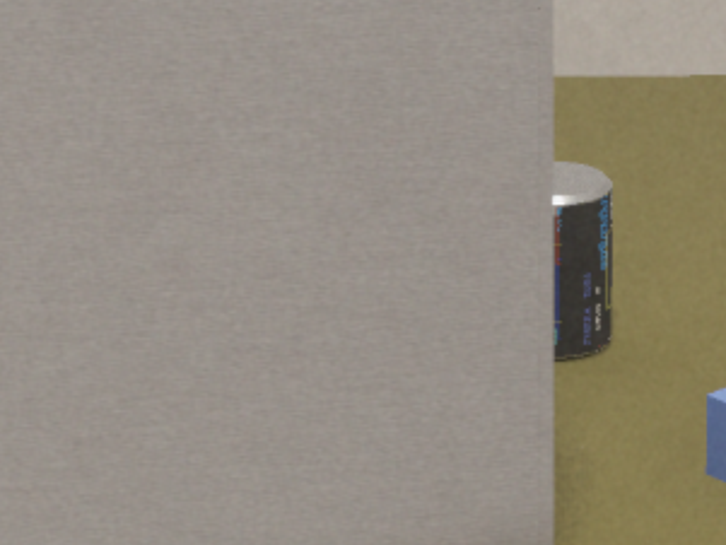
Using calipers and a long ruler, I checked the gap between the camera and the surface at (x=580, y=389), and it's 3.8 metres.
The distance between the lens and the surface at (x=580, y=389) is 3.8 metres.
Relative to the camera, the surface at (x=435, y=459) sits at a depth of 3.3 metres.
